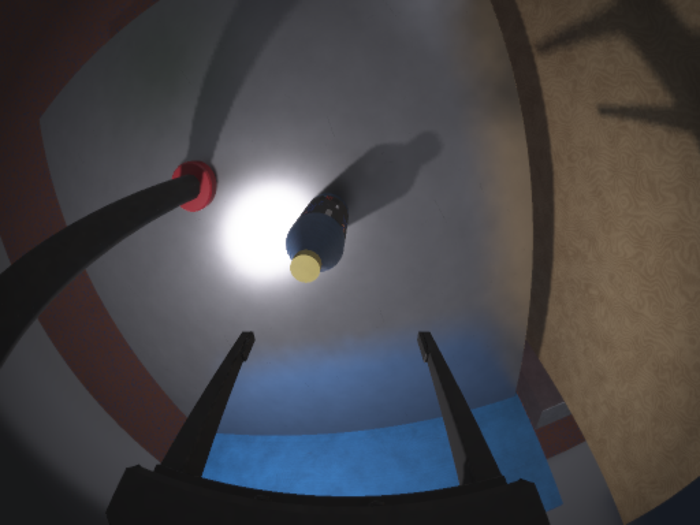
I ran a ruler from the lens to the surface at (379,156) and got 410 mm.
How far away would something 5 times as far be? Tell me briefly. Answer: Going by the figure you gave, it's 2050 mm.
